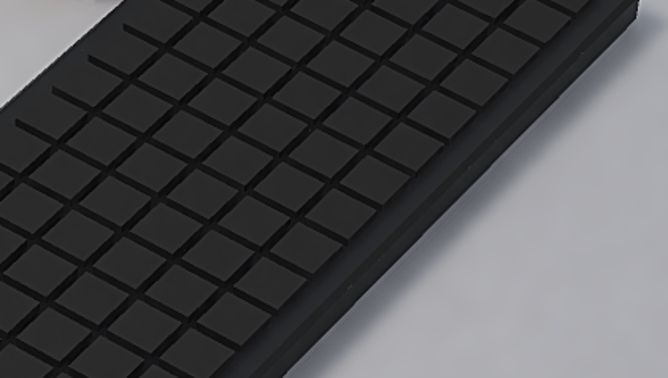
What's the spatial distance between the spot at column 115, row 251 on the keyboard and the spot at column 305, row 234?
0.2 feet

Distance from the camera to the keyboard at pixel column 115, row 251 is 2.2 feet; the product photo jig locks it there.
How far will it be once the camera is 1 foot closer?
1.2 feet

